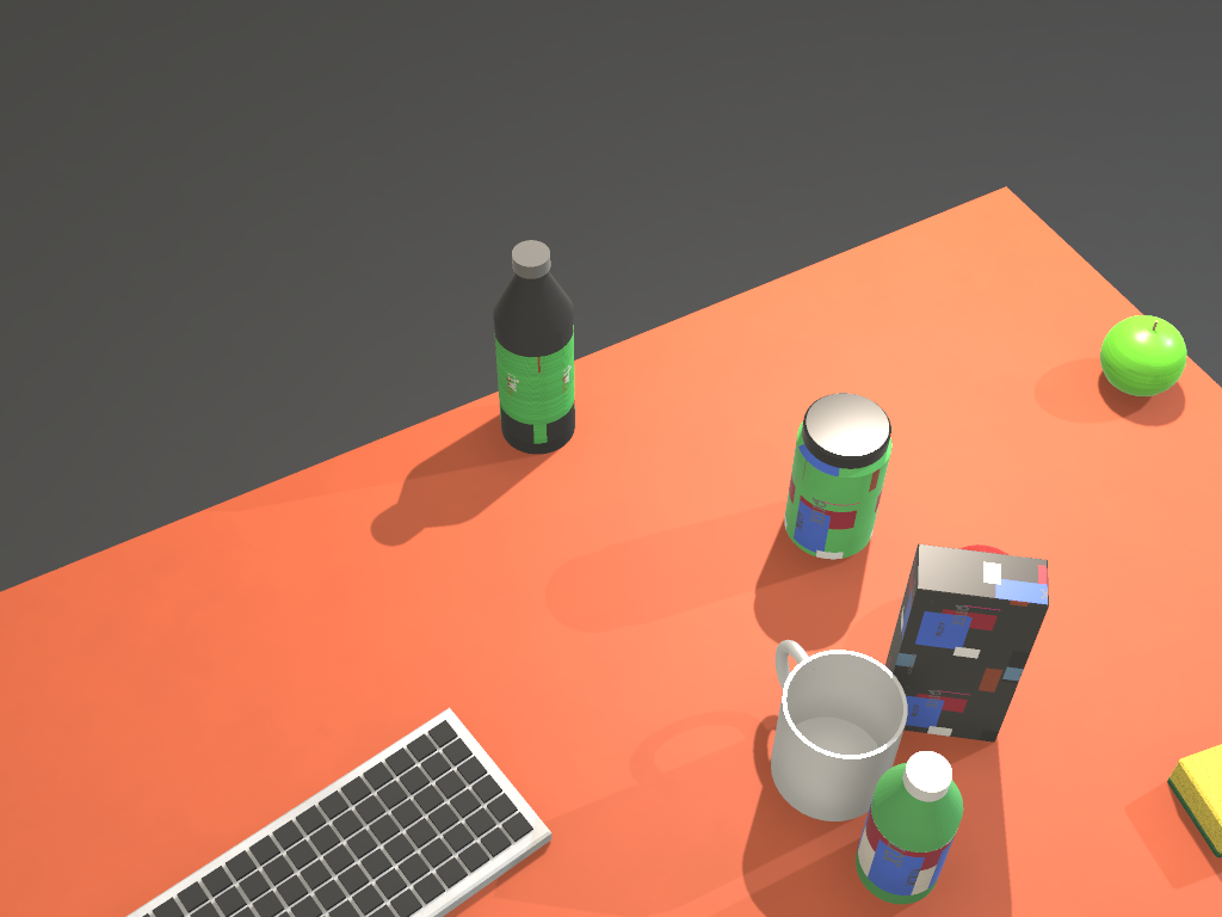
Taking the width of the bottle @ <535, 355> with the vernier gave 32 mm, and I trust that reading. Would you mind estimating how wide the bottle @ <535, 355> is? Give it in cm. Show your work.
Actual span: about 3.2 cm (as stated)
No estimate is needed, so the answer is 3.2 cm.
